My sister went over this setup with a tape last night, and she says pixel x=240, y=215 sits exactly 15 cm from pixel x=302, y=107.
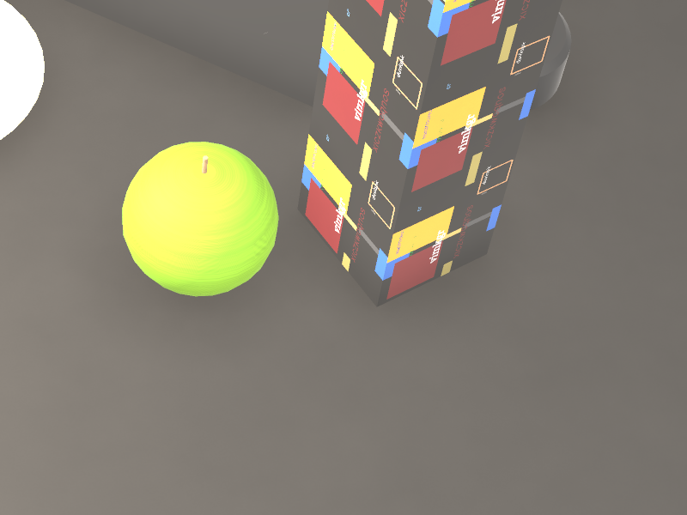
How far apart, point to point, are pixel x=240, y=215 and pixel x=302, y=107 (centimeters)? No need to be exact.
15 cm
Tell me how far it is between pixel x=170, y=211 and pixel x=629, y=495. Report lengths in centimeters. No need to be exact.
25 cm
